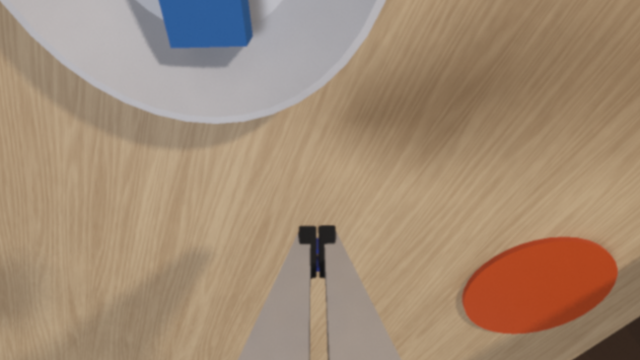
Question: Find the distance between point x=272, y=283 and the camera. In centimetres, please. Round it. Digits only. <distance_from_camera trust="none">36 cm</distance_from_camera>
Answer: 25

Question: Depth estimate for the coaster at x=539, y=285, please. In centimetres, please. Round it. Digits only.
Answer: 25

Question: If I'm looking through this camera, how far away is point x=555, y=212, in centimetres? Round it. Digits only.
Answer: 22

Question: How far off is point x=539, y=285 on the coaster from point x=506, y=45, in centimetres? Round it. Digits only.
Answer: 18

